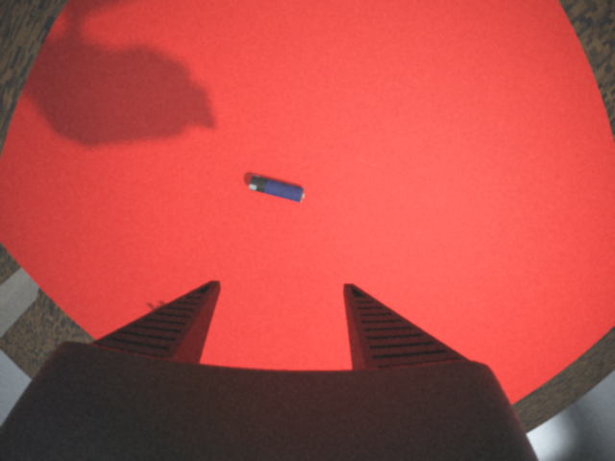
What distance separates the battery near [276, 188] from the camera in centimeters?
26.7
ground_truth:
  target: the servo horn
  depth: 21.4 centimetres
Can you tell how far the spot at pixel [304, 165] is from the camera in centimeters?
27.1
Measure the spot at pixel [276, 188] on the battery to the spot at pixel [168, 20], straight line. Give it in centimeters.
19.7
